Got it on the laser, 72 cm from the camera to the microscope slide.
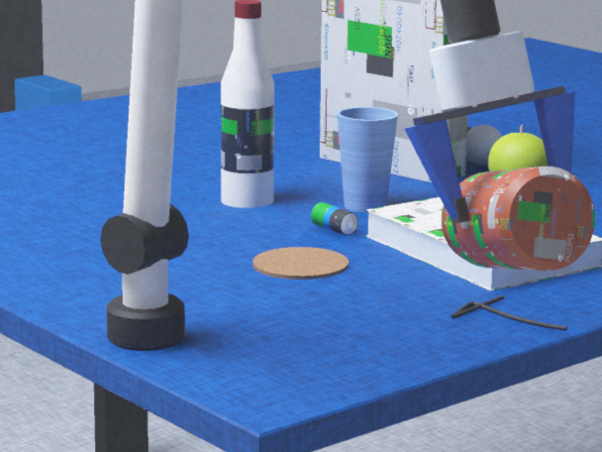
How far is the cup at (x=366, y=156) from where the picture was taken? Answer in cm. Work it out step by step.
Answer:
Actual span ≈ 5.7 cm
Edge pixels: (341, 159), (391, 159)
Apparent span = 391 - 341 = 50 px
Focal length ≈ 1760 px
Depth = focal length · actual span / apparent span = 1760 · 5.7 / 50 = 200.6 cm
